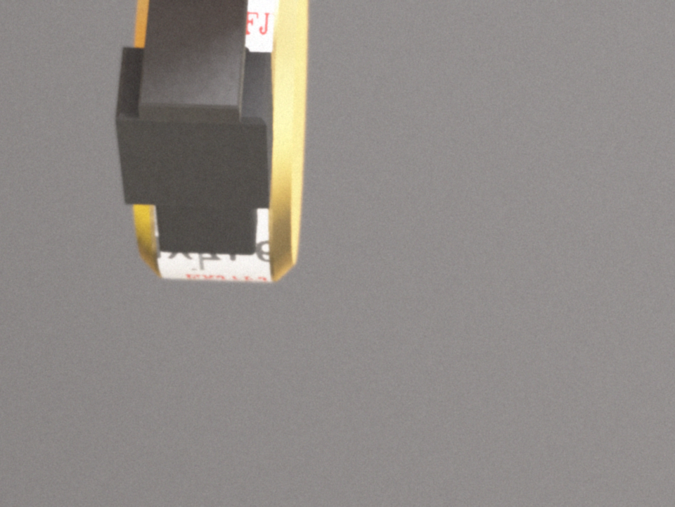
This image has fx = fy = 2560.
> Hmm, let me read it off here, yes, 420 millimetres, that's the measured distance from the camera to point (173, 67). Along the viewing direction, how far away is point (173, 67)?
420 millimetres
